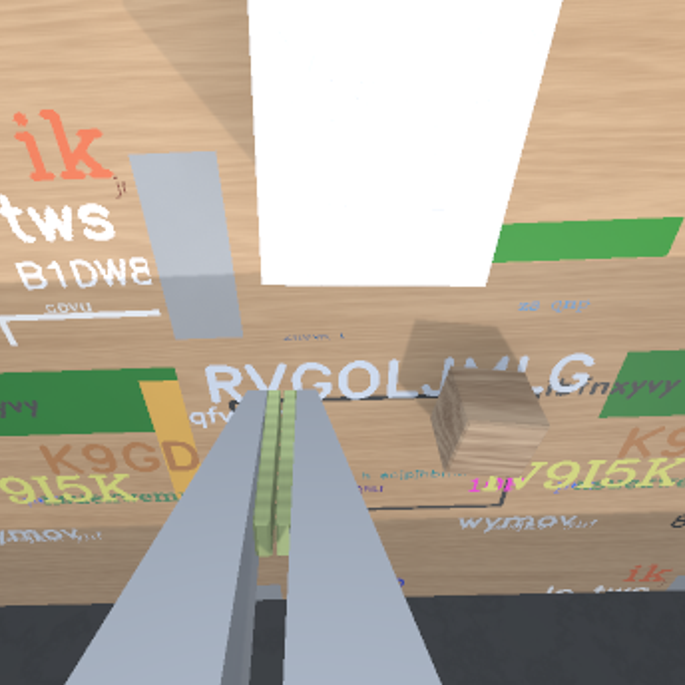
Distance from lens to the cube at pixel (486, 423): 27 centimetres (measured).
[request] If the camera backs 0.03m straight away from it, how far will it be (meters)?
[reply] 0.3m
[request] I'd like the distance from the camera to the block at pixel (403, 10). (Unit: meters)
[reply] 0.122m
